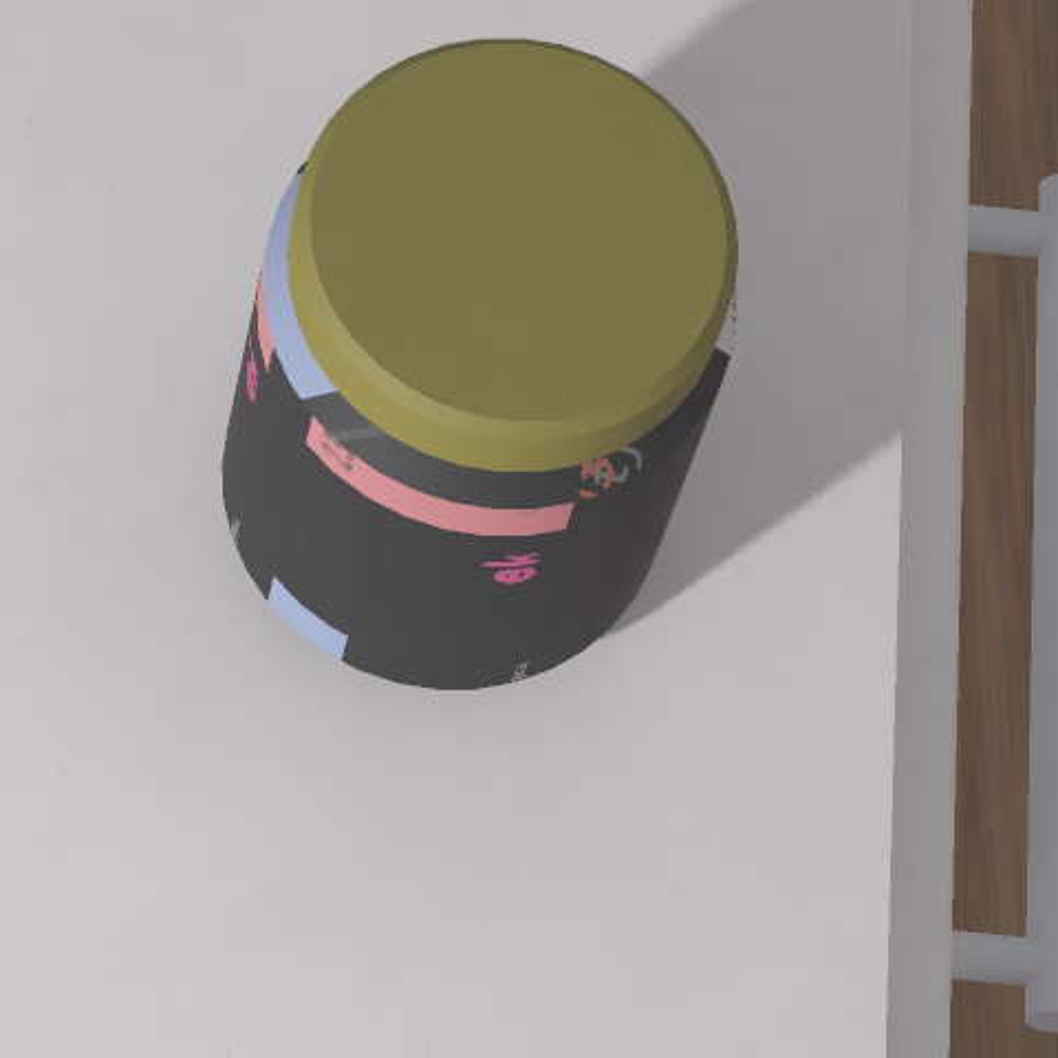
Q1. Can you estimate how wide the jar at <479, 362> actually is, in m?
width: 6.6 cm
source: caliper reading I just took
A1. 0.066 m wide.

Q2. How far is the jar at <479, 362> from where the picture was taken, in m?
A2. Depth: 0.86 m.

